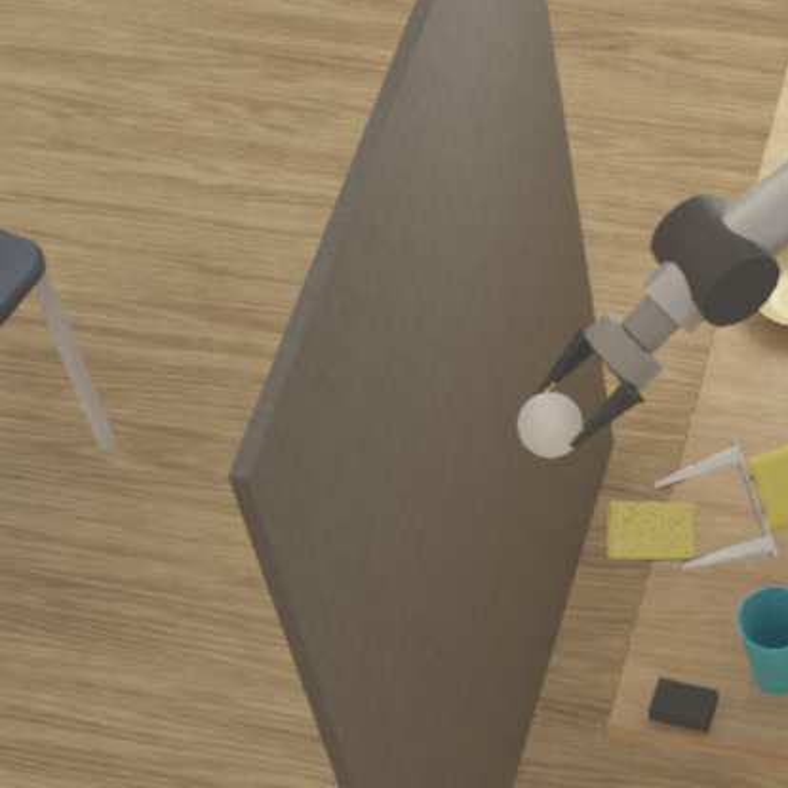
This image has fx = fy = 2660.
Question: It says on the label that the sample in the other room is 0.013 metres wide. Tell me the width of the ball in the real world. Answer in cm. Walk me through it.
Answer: Depth ≈ 271.5 cm
Edges: (521, 411), (573, 435)
Size in pixels = √((573 − 521)² + (435 − 411)²) = 57 px
Real size = depth × size in pixels ÷ focal length = 271.5 × 57 ÷ 2660 = 5.8 cm
